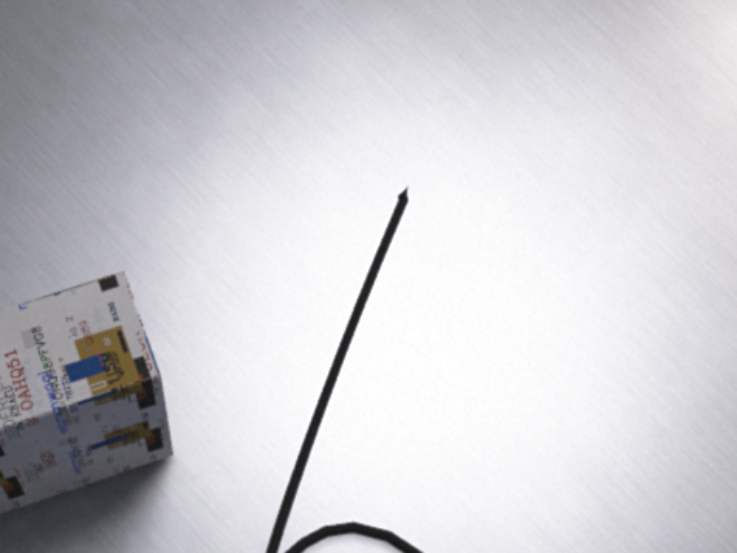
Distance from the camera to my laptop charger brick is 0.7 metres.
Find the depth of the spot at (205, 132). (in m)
0.703 metres
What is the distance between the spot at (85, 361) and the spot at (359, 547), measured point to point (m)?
0.142 metres
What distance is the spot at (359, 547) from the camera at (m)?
0.644 metres
